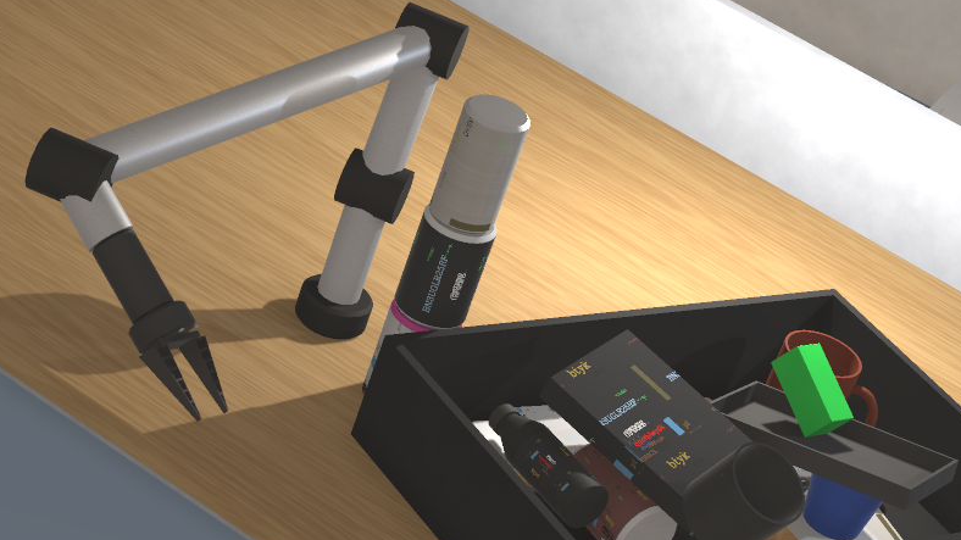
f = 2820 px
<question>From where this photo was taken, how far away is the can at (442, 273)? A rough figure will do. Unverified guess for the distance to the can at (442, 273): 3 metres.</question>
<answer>2.7 metres</answer>
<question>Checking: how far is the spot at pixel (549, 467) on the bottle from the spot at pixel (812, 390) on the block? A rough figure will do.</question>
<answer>0.3 metres</answer>
